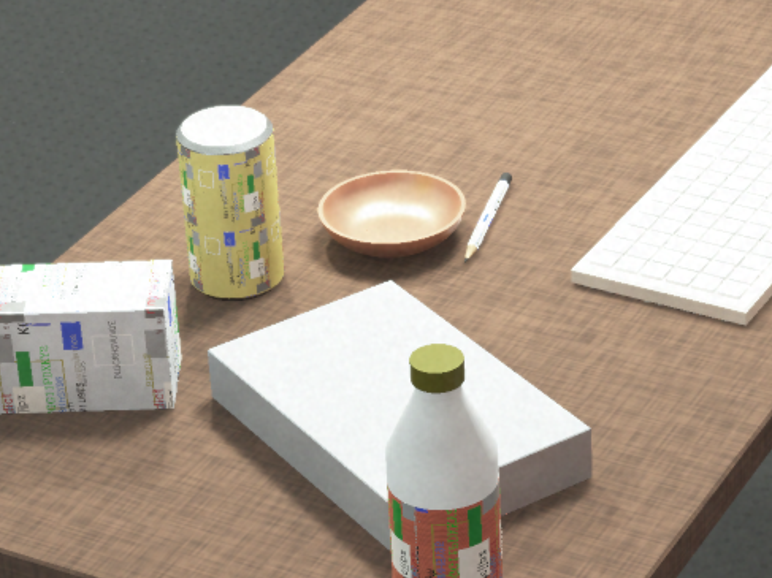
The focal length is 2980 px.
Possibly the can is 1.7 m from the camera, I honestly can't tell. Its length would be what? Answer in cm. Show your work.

Distance from the camera ≈ 204.3 cm
Edge pixels: (222, 106), (238, 300)
Size in pixels = √((238 - 222)² + (300 - 106)²) = 195 px
Real size = distance from the camera · size in pixels / focal length = 204.3 · 195 / 2980 = 13.4 cm
